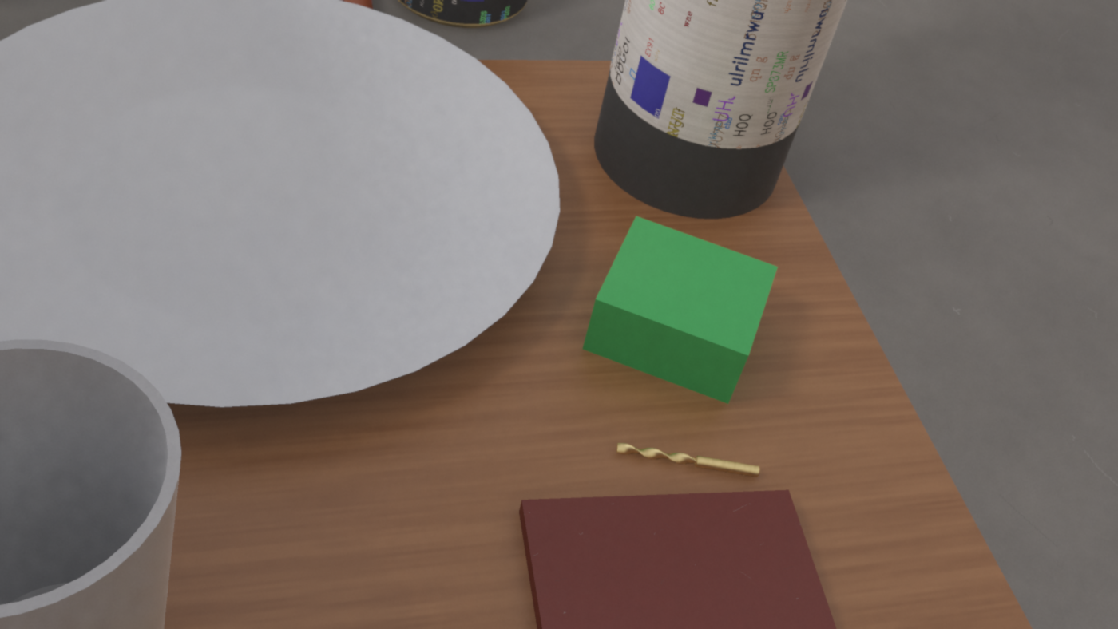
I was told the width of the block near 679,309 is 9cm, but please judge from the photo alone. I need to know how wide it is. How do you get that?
Depth: about 43.7 cm
Edge pixels: (605, 280), (754, 335)
Apparent span = sqrt((754 - 605)^2 + (335 - 280)^2) = 159 px
Focal length: about 1170 px
Physical span = depth * apparent span / focal length = 43.7 * 159 / 1170 = 5.9 cm
